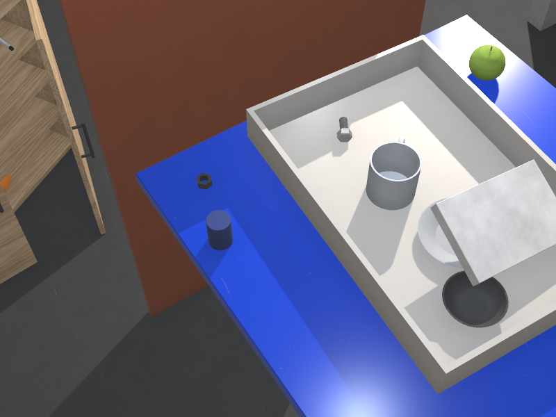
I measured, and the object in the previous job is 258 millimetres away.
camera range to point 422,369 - 1193 millimetres.
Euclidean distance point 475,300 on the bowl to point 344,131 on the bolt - 402 millimetres.
